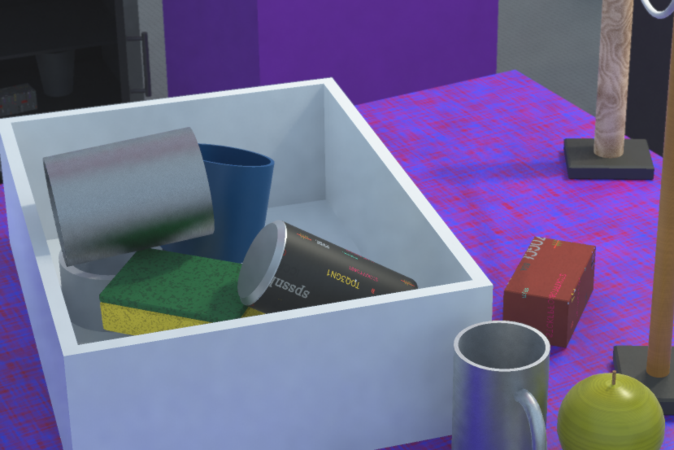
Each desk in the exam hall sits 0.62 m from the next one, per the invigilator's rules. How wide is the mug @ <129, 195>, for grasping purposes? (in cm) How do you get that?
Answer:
Distance from the camera ~ 121.6 cm
Opposite edges: (53, 212), (206, 178)
Size in pixels = sqrt((206 - 53)**2 + (212 - 178)**2) = 157 px
Focal length ~ 1660 px
True size = distance from the camera * size in pixels / focal length = 121.6 * 157 / 1660 = 11.5 cm
